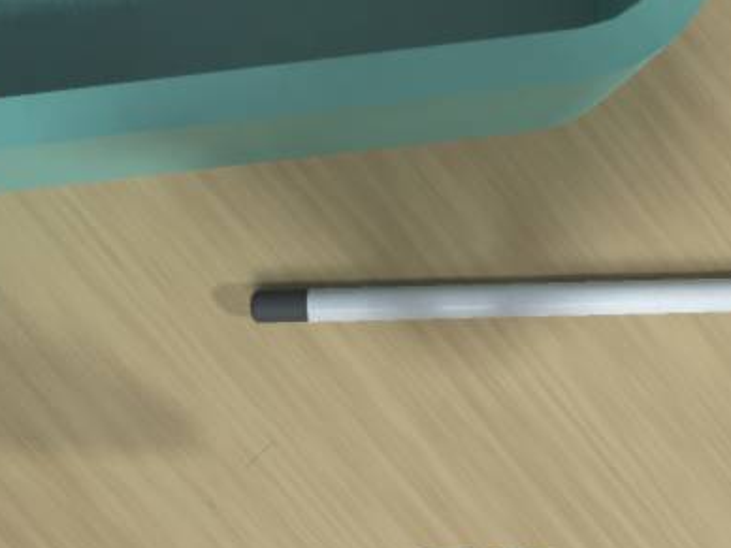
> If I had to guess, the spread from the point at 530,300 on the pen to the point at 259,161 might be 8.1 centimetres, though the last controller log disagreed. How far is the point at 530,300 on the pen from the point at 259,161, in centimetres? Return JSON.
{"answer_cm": 6.9}
